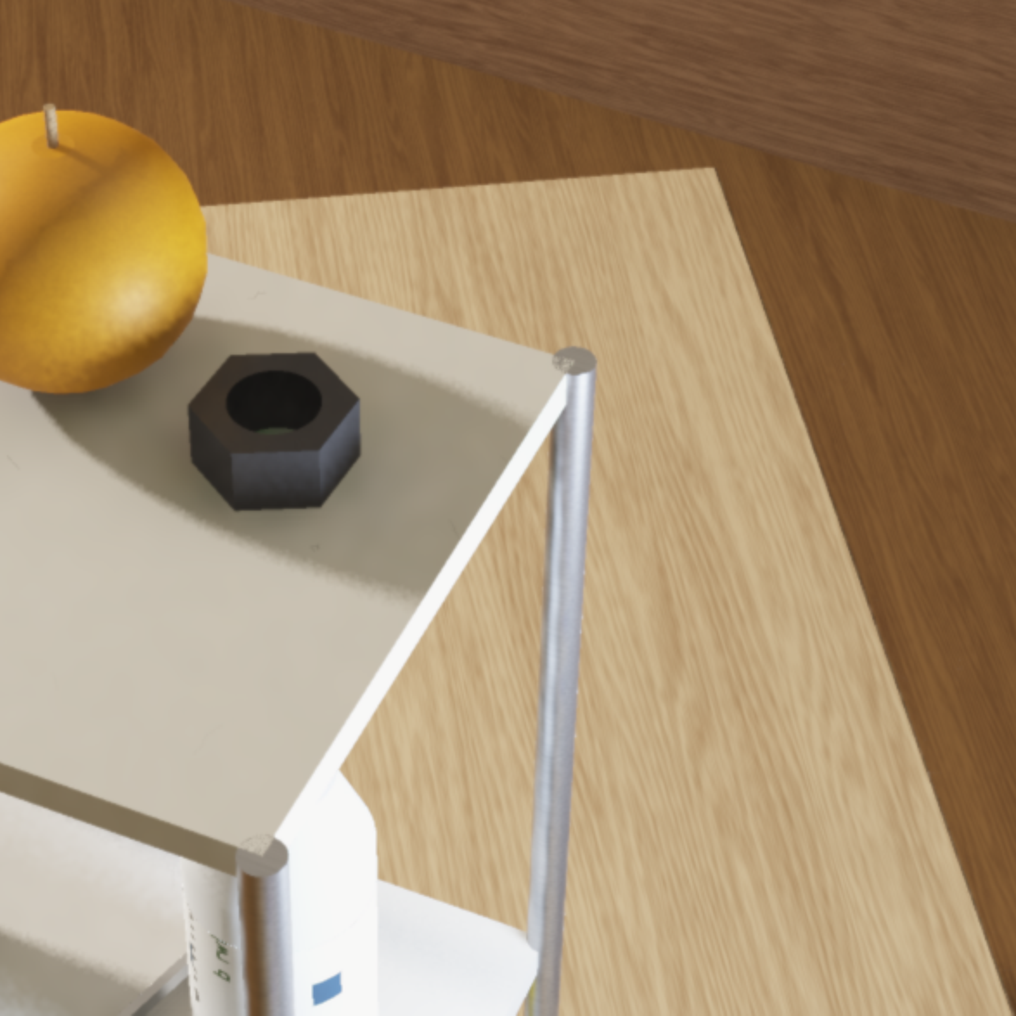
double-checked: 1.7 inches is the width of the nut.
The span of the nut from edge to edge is 1.7 inches.
